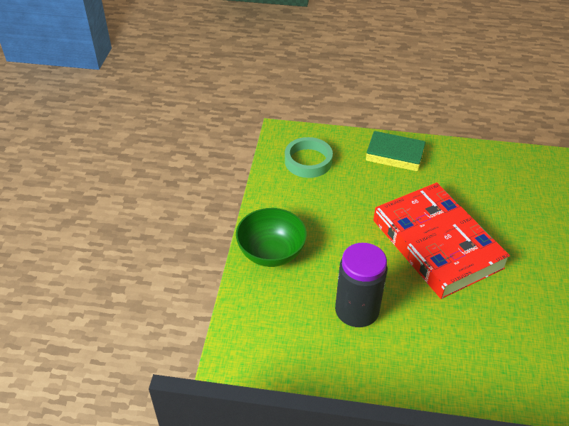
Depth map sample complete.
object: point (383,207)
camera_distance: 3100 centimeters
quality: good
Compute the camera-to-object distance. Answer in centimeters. About 121.3 centimeters, going by the photo. Is 3100 centimeters a typo?
